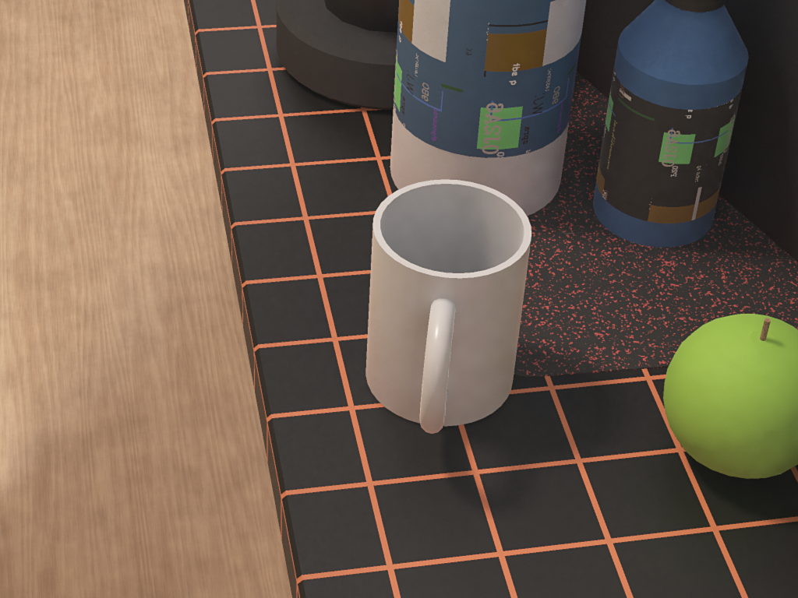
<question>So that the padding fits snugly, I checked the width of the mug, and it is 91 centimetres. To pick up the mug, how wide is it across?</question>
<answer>About 6.3 centimetres, going by the photo. Is 91 centimetres a typo?</answer>
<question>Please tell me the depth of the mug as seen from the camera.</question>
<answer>65.8 centimetres</answer>
